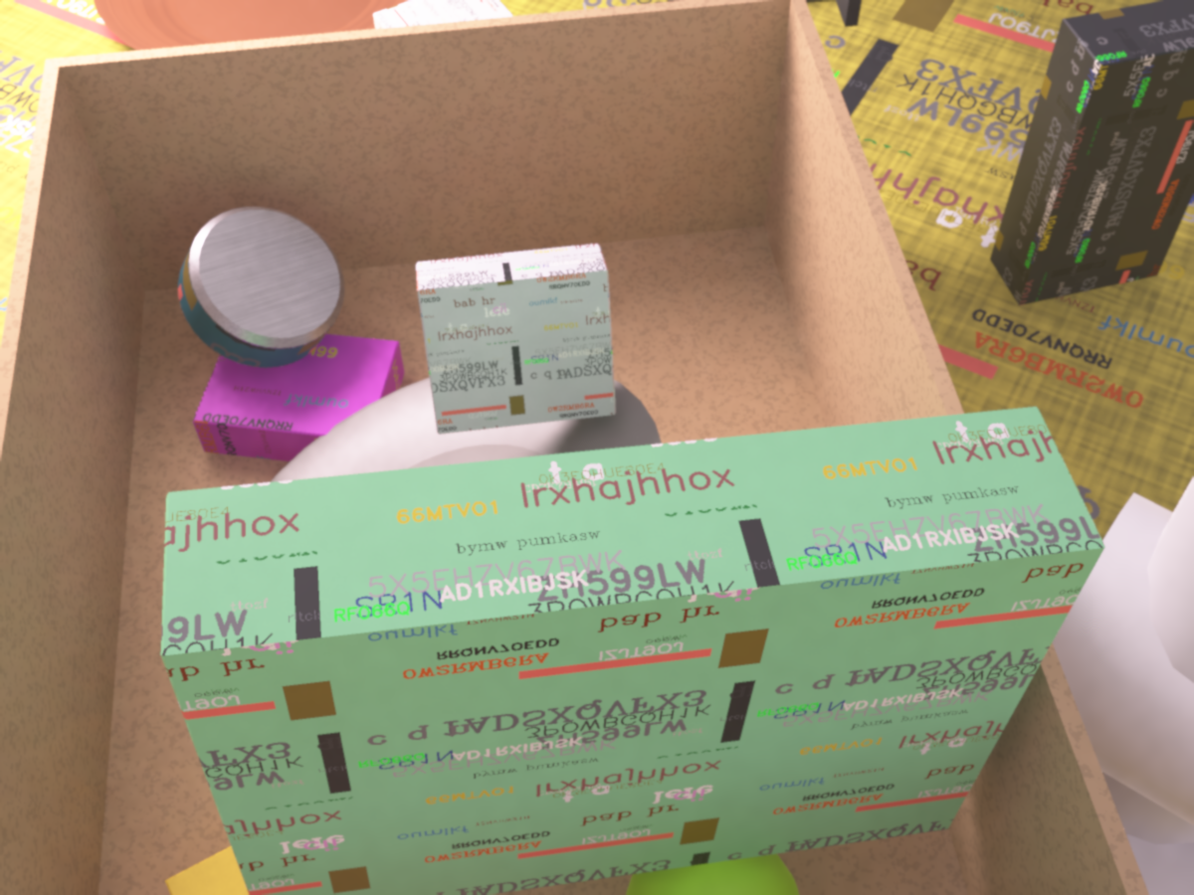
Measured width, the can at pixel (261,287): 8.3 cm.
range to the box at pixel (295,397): 76.2 cm
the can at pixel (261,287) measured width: 8.3 cm
